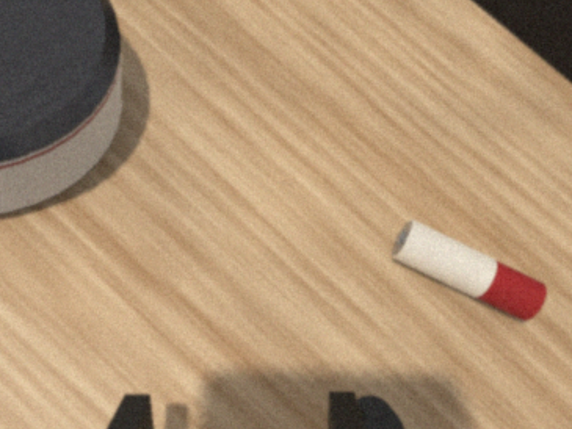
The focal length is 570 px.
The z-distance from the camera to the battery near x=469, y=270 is 0.181 meters.
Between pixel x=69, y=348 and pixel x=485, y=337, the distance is 0.13 meters.
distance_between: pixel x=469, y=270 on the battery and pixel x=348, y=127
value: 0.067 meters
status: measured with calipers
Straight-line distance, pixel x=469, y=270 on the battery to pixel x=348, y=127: 0.067 meters.
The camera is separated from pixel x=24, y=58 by 0.146 meters.
